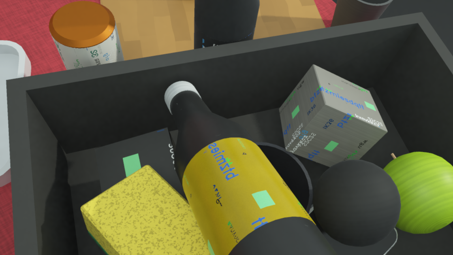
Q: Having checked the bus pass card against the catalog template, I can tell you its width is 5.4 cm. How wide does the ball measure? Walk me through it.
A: Distance from the camera ≈ 29.3 cm
Opposite edges: (312, 203), (400, 203)
Size in the image = 400 - 312 = 88 px
Focal length ≈ 390 px
Real size = distance from the camera × size in the image / focal length = 29.3 × 88 / 390 = 6.6 cm
